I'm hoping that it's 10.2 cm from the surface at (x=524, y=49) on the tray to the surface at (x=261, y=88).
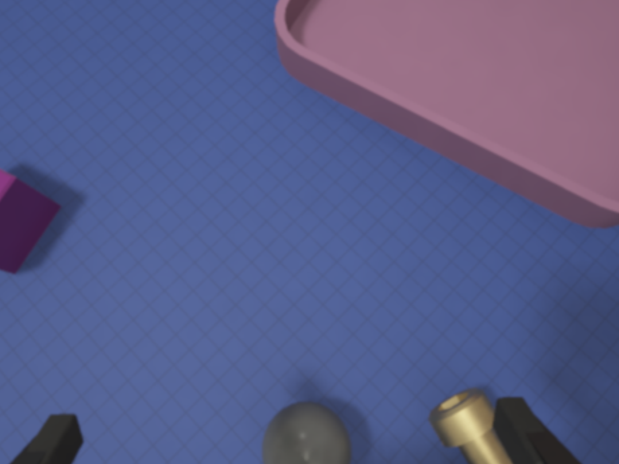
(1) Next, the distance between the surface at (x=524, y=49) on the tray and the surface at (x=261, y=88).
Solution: 16.8 cm
